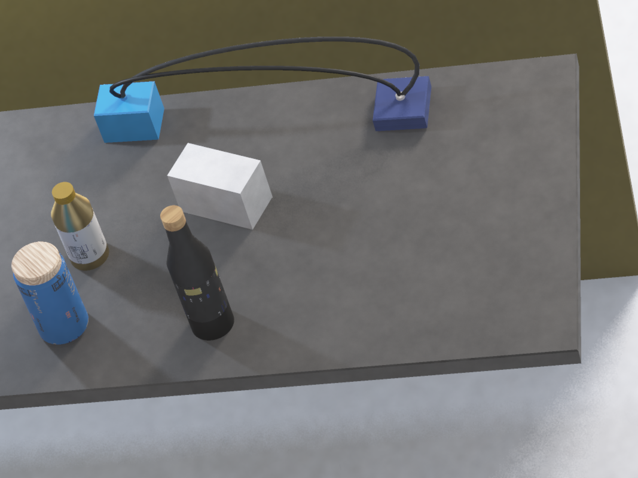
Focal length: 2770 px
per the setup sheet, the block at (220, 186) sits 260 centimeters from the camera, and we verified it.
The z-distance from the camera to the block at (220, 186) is 260 centimeters.
